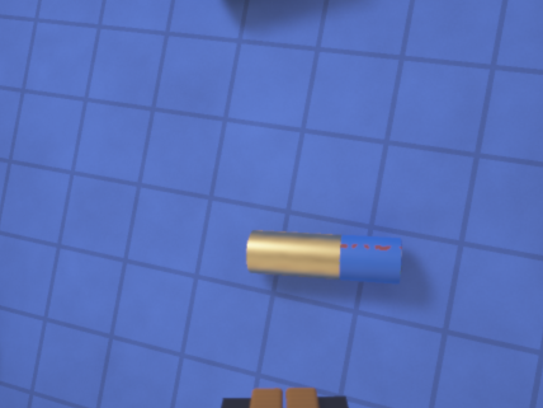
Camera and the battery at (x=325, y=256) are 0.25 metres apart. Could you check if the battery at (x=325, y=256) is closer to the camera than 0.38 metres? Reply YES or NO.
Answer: YES
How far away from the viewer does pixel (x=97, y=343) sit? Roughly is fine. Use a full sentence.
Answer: The camera depth at pixel (x=97, y=343) is 0.31 metres.
